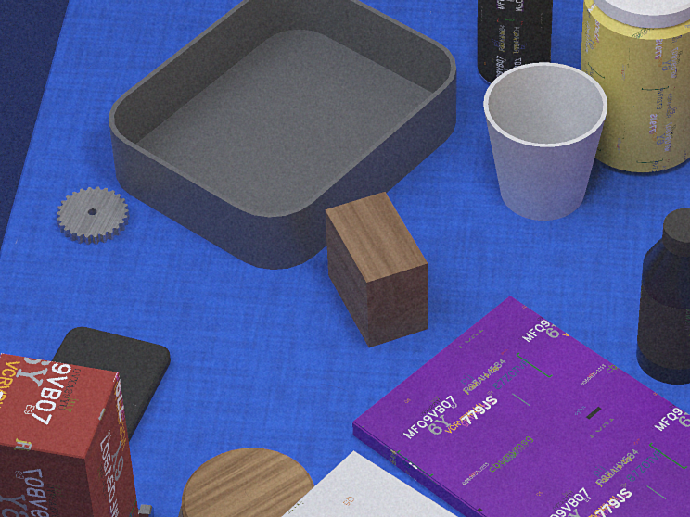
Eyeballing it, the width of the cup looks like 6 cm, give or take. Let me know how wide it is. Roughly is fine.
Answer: 8 cm
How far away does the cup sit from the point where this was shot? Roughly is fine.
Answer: 186 cm
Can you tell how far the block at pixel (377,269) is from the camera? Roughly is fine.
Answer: 173 cm
